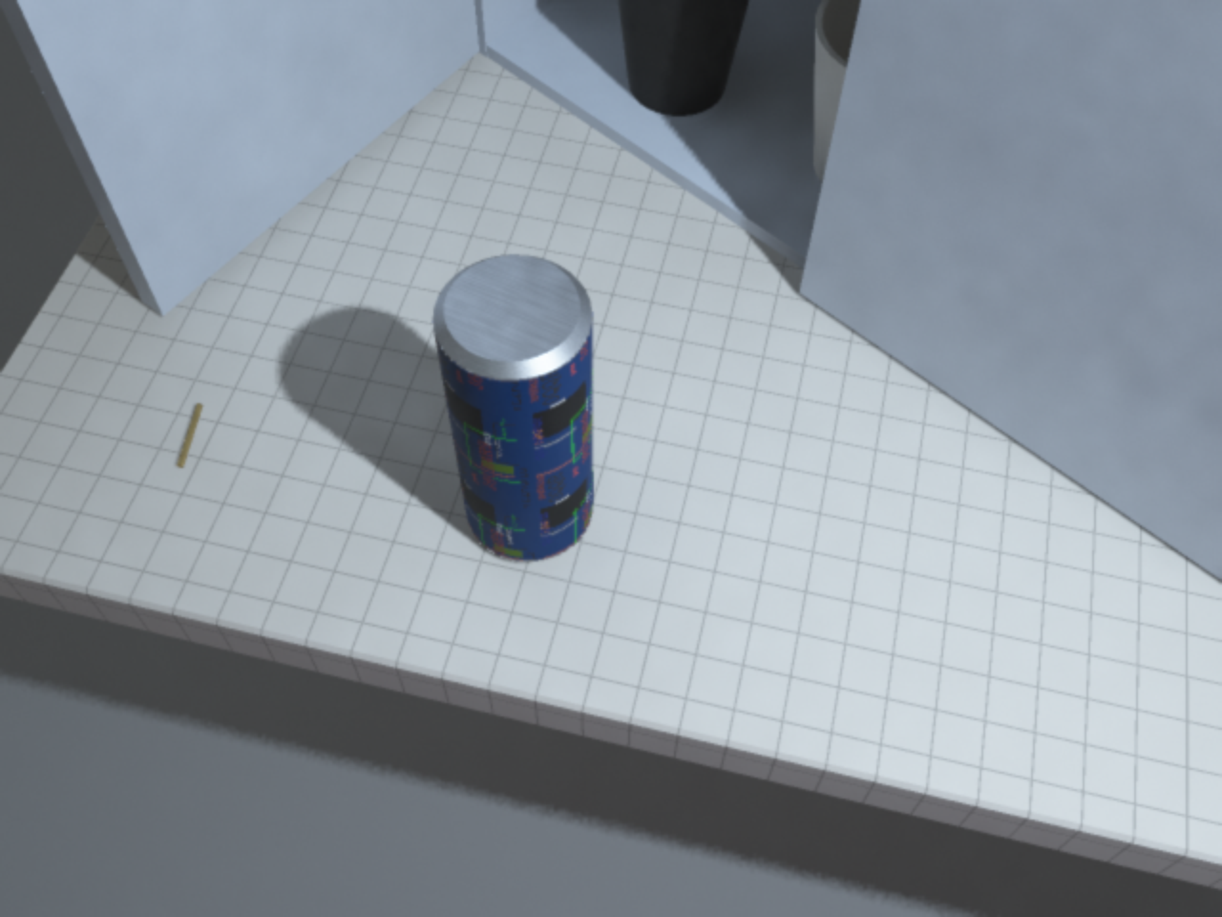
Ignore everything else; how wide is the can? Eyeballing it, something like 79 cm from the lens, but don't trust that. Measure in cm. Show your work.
Distance ≈ 43.7 cm
Opposite edges: (448, 410), (593, 405)
Apparent size = sqrt((593 - 448)^2 + (410 - 405)^2) = 145 px
Focal length ≈ 1250 px
Real size = distance * apparent size / focal length = 43.7 * 145 / 1250 = 5.1 cm
